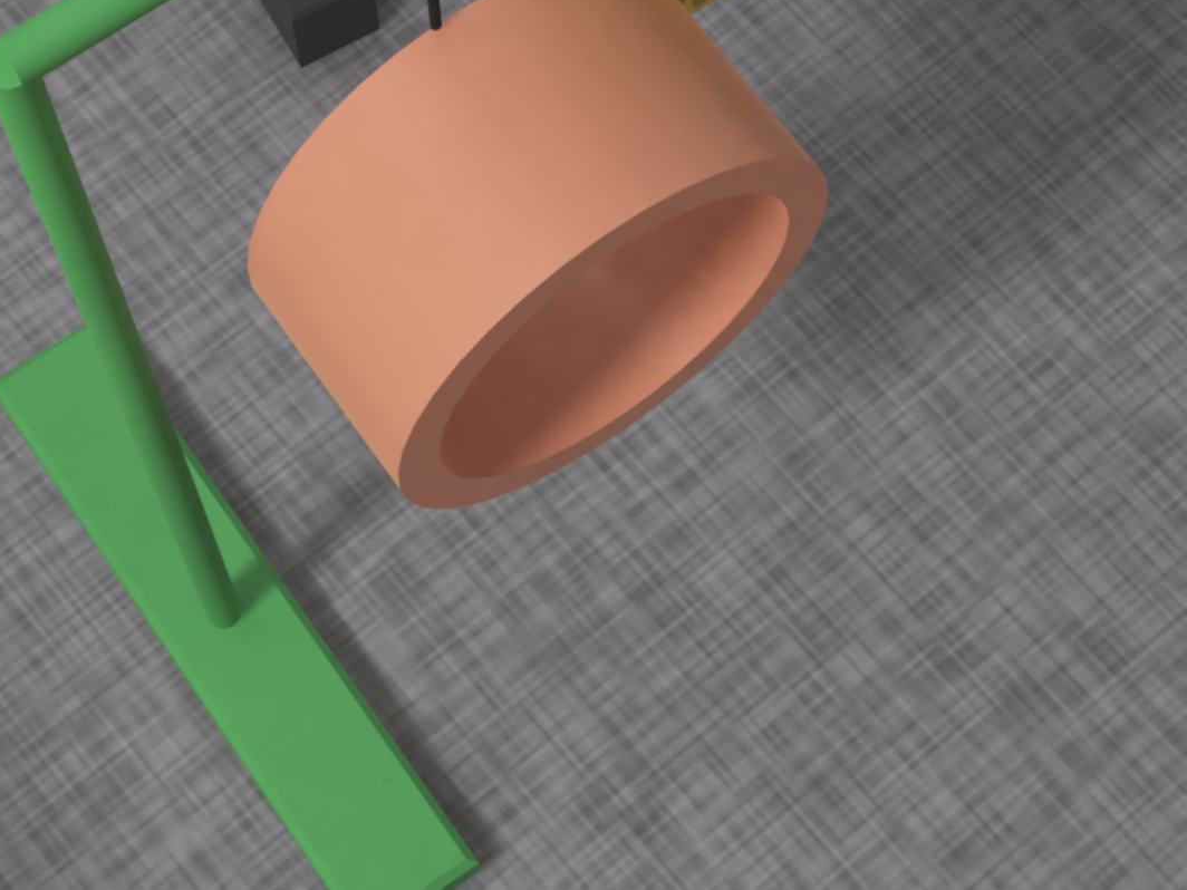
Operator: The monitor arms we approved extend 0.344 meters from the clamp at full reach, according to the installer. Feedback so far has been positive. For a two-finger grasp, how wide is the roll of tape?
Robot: 0.09 meters.
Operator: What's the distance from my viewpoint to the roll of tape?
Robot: 0.457 meters.
